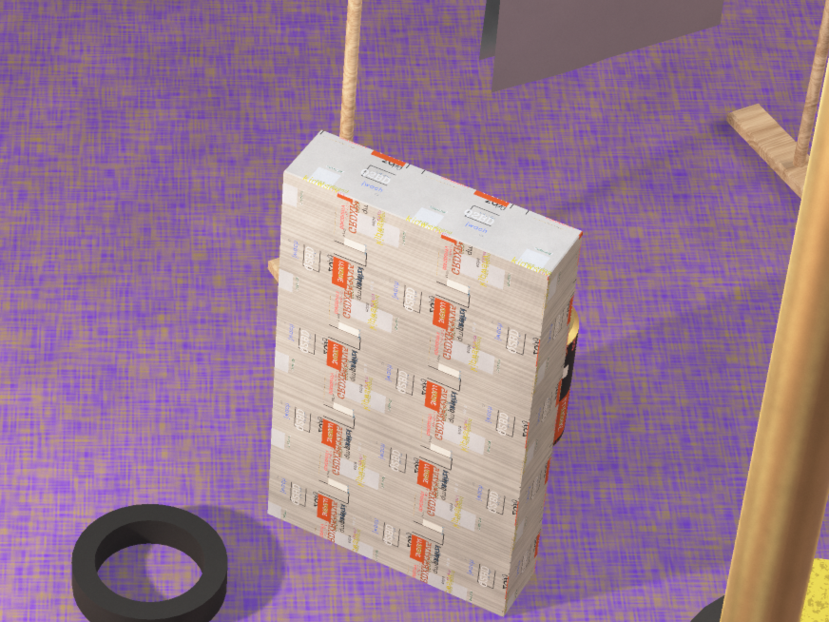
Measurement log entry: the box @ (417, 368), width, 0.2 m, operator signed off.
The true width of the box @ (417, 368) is 0.2 m.
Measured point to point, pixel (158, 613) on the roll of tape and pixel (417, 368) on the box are 0.25 m apart.
